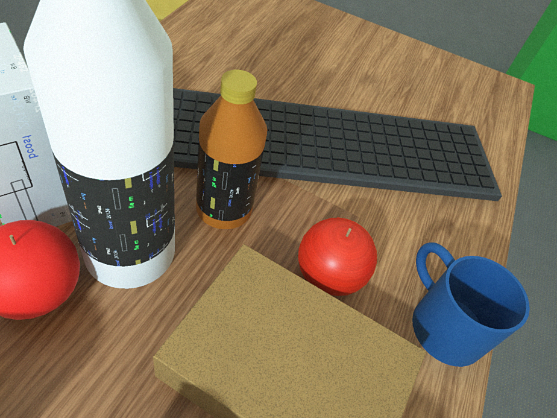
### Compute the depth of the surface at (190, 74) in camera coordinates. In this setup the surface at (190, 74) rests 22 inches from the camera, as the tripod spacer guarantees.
It's 22 inches.

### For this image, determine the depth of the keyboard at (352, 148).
19.8 inches.

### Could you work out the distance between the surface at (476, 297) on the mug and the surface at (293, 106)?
I get 10.7 inches.

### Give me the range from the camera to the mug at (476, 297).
15.8 inches from the camera.

